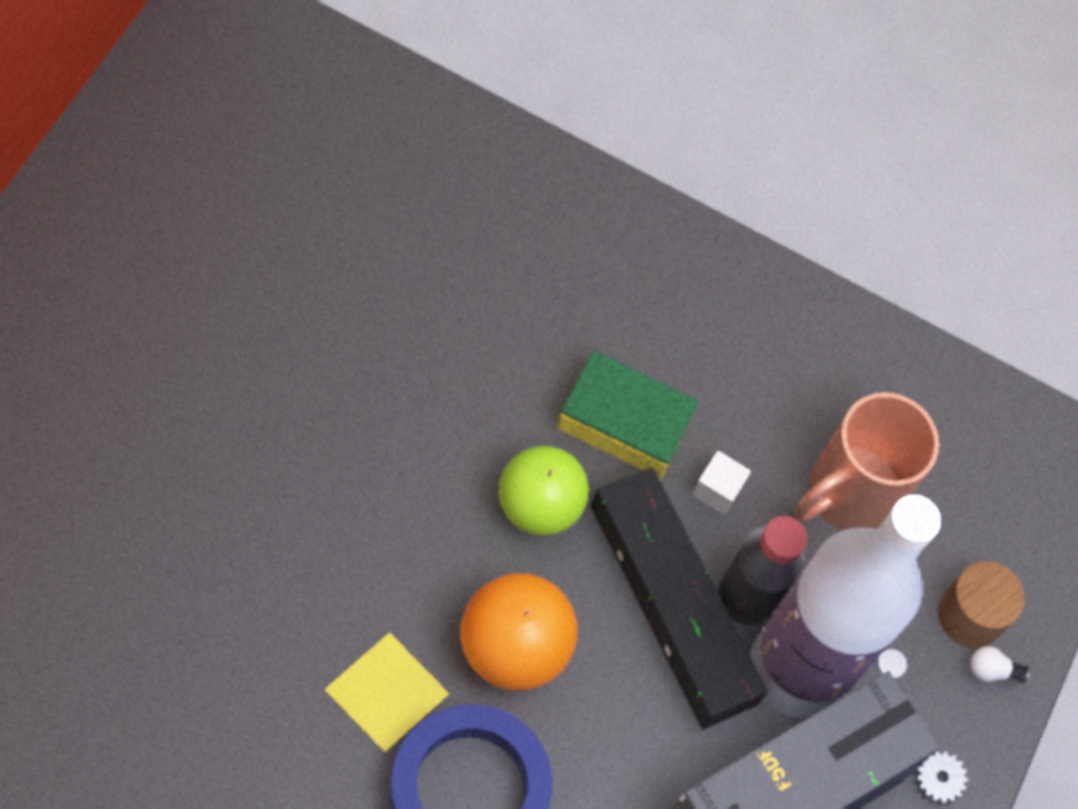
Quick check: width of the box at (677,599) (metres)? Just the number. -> 0.05
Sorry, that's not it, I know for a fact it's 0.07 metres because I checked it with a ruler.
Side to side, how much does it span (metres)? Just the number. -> 0.07
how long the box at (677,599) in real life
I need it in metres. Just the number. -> 0.25
